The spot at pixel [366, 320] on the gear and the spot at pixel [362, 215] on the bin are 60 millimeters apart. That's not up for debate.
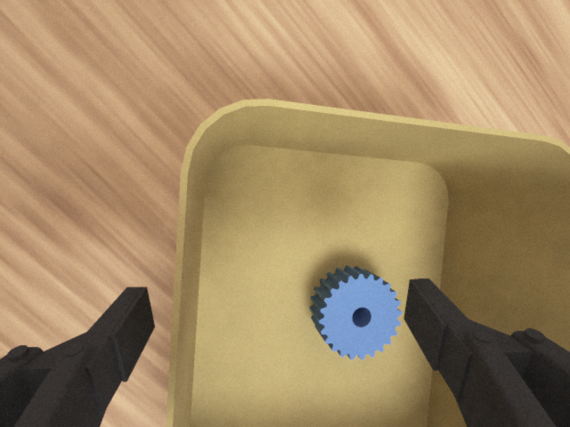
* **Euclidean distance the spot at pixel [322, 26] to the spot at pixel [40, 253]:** 196 millimeters
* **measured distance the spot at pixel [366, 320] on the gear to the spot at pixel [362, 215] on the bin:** 60 millimeters
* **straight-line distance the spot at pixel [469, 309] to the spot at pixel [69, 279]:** 218 millimeters
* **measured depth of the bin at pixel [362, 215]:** 189 millimeters
